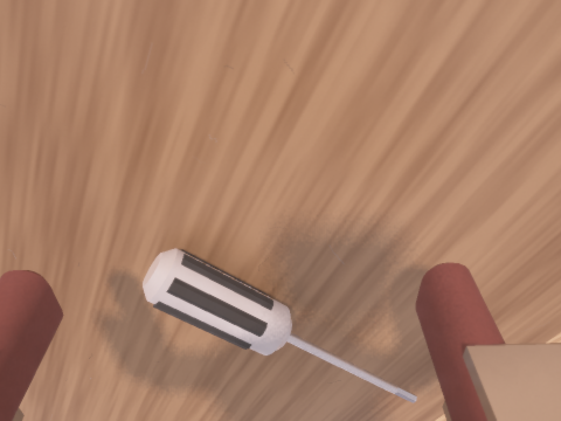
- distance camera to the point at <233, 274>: 0.135 m
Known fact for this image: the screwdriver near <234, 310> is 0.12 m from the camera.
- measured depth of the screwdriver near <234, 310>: 0.12 m
